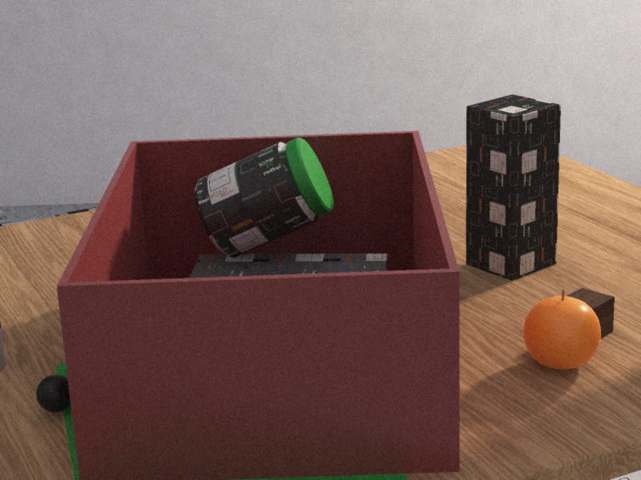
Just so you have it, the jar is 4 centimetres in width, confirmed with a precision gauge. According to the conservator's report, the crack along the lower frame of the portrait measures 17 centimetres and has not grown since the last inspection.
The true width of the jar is 4 centimetres.
